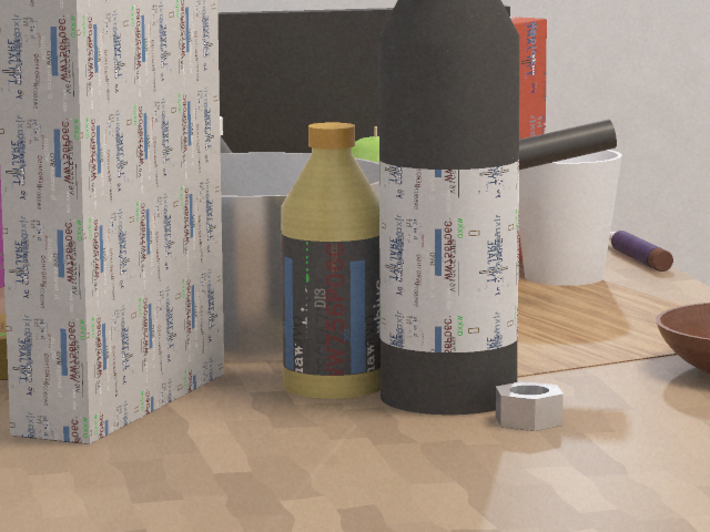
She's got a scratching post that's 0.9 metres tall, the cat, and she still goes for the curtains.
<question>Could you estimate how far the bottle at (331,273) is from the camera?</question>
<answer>Maybe 1.48 metres.</answer>
